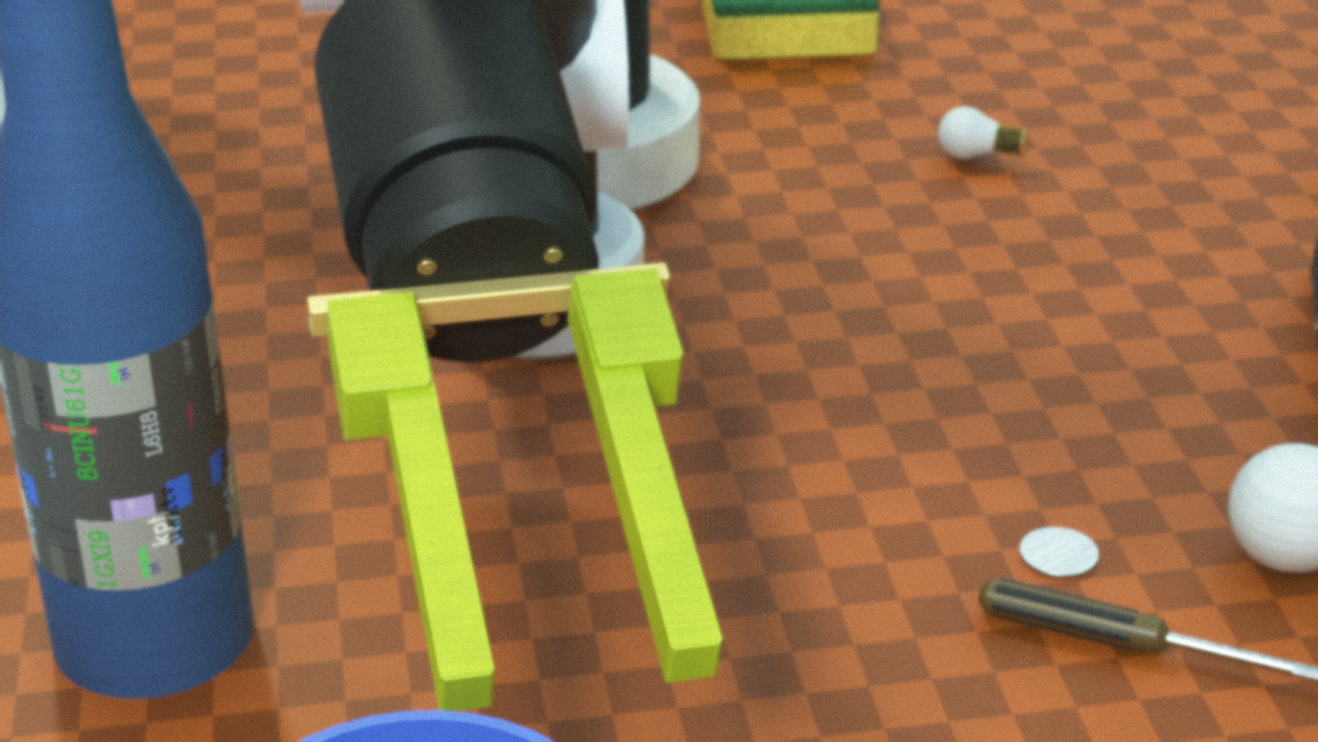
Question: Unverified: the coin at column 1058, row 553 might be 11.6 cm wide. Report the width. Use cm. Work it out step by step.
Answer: Distance ≈ 71.1 cm
Opposite edges: (1020, 553), (1098, 553)
Size in the image = 1098 - 1020 = 78 px
Focal length ≈ 2260 px
Physical size = distance * size in the image / focal length = 71.1 * 78 / 2260 = 2.5 cm
